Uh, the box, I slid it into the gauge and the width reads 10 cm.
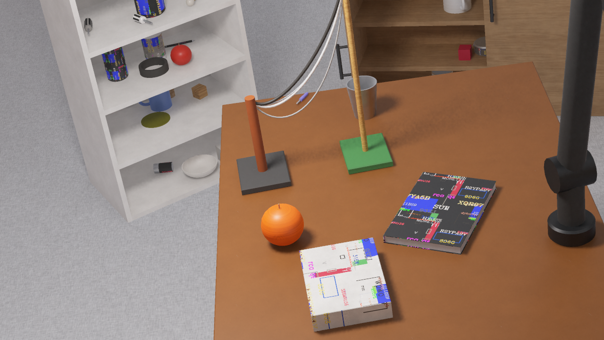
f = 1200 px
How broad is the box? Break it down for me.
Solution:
Real span = 10.0 cm (your figure)
No estimate is needed, so the answer is 10.0 cm.
